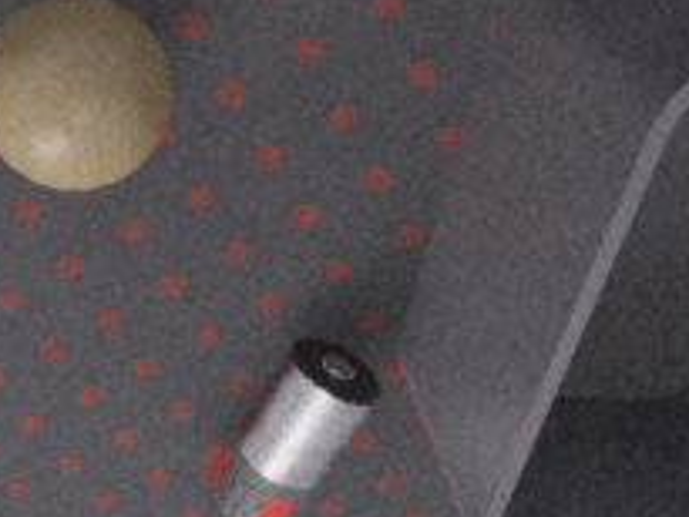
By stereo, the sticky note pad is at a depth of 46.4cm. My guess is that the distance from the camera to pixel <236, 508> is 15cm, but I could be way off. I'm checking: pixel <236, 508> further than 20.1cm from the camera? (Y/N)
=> Y.
